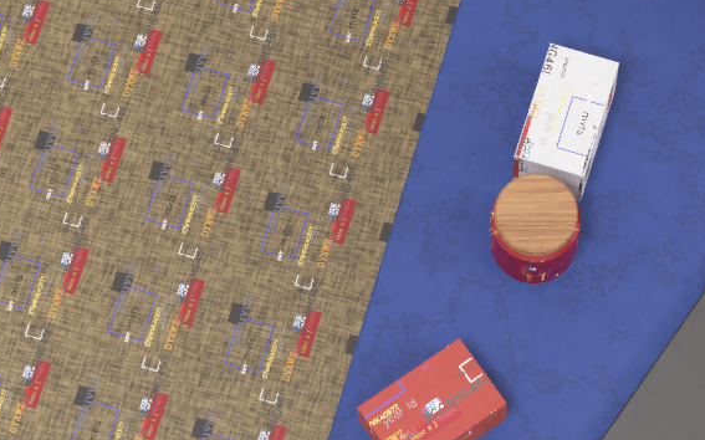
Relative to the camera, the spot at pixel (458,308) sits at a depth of 225 cm.
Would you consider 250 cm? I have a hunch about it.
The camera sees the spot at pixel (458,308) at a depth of 225 cm.
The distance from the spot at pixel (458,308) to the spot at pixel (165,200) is 82 cm.
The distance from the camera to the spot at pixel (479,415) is 216 cm.
